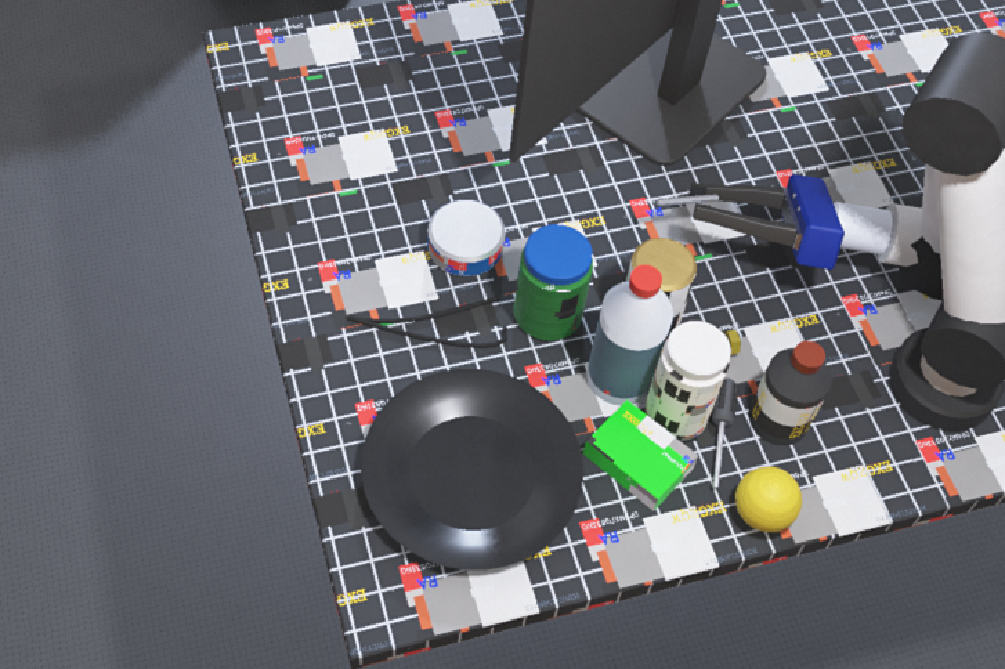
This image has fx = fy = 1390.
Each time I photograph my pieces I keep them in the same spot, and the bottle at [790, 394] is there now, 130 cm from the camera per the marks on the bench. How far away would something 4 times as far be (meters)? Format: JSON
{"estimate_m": 5.2}
